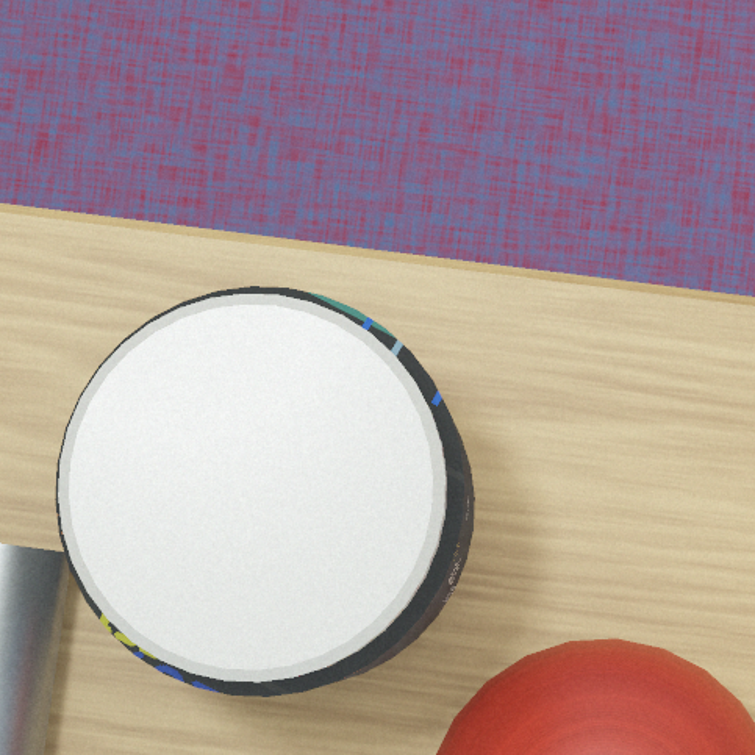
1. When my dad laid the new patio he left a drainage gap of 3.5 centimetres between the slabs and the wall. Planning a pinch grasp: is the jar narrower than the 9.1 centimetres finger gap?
yep
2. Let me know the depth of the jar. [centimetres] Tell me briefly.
It's 63.1 centimetres away.
